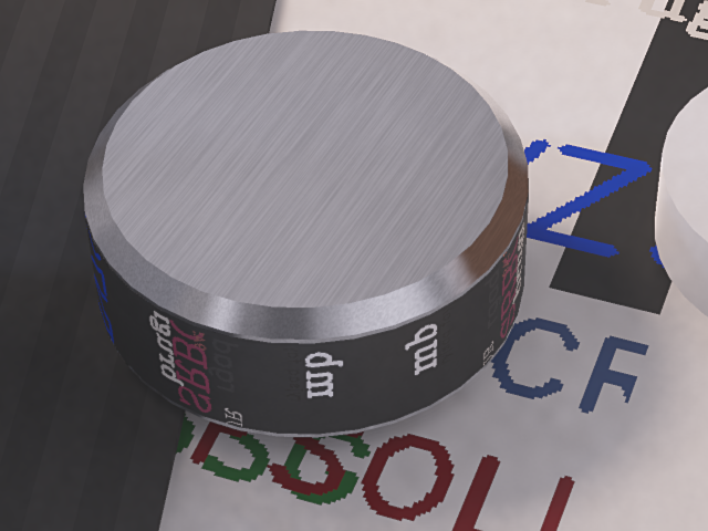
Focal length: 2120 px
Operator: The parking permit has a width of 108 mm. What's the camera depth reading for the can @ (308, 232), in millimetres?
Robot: 388
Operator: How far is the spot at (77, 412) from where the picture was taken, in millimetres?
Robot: 405
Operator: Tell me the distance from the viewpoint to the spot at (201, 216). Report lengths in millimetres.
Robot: 391
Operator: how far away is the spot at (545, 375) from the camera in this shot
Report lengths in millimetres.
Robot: 412
